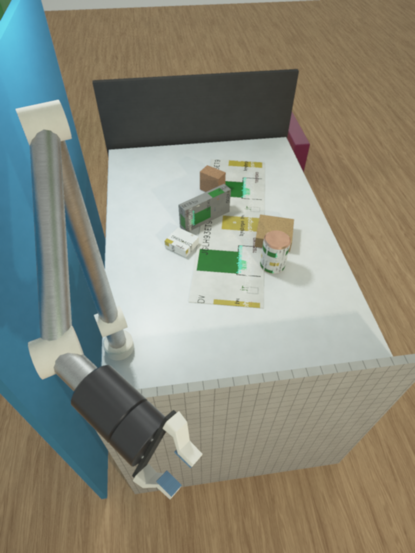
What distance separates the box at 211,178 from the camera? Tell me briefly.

The depth is 133.7cm.

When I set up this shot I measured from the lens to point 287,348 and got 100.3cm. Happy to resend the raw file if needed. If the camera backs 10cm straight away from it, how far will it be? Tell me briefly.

That comes to 110.3cm.

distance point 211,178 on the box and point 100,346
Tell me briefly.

Straight line: 76.1cm.

